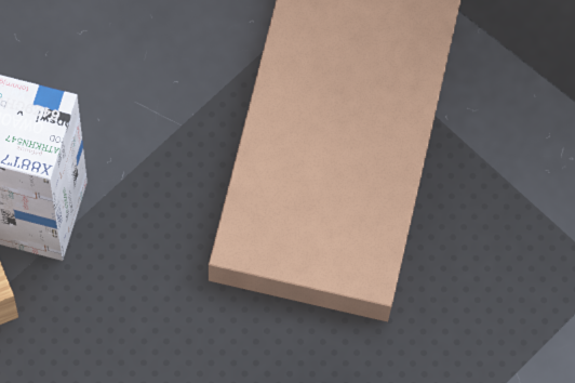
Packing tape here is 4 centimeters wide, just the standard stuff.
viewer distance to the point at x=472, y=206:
175 centimeters
